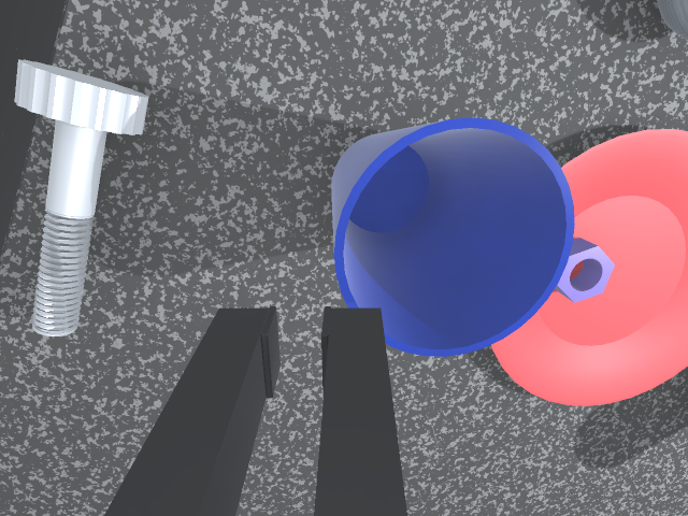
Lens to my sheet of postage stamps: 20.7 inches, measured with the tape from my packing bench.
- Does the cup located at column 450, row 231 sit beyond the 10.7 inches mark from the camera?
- No
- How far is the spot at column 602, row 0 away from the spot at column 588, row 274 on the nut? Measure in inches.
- The distance is about 6 inches.
